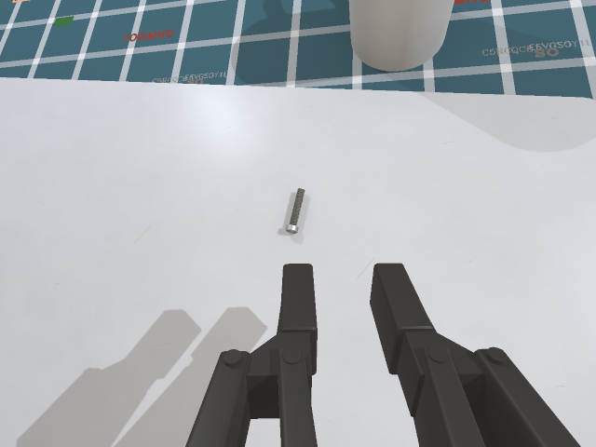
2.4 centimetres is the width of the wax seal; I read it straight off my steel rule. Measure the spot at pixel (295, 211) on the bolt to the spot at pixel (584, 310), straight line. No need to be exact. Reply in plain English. Measured point to point, the spot at pixel (295, 211) on the bolt and the spot at pixel (584, 310) are 16 centimetres apart.
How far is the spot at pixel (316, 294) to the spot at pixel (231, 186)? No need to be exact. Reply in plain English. The spot at pixel (316, 294) and the spot at pixel (231, 186) are 9 centimetres apart.
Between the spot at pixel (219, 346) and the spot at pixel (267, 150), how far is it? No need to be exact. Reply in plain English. The Euclidean distance from the spot at pixel (267, 150) to the spot at pixel (219, 346) measures 13 centimetres.
